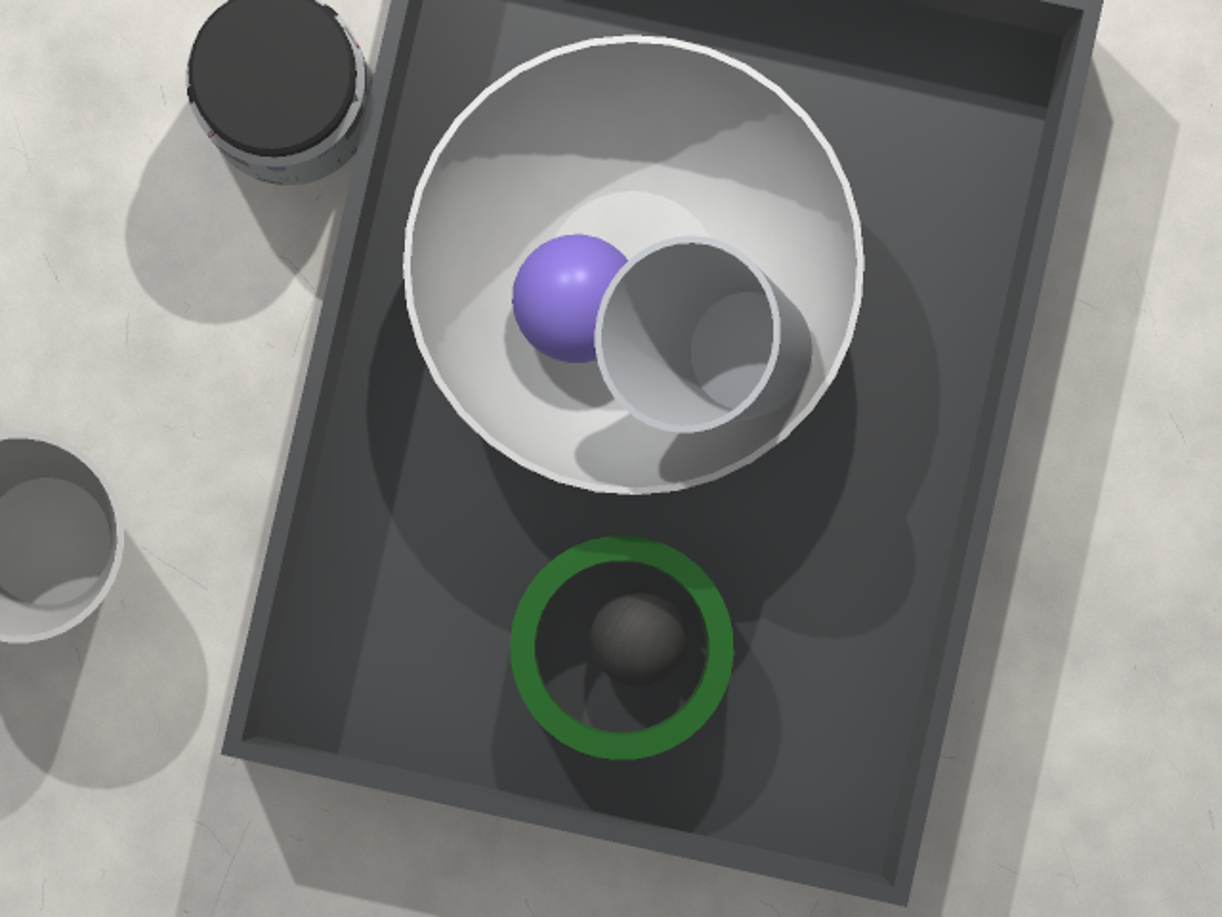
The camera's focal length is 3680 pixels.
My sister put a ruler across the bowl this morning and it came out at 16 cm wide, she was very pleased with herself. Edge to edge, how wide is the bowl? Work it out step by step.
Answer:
Real size ≈ 16.0 cm (given)
Answer: 16.0 cm
